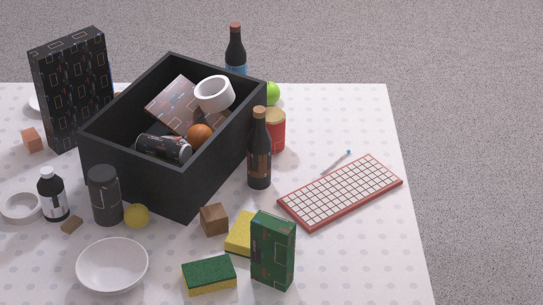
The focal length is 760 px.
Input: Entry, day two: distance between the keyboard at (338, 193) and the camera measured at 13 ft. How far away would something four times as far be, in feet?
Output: 52 ft
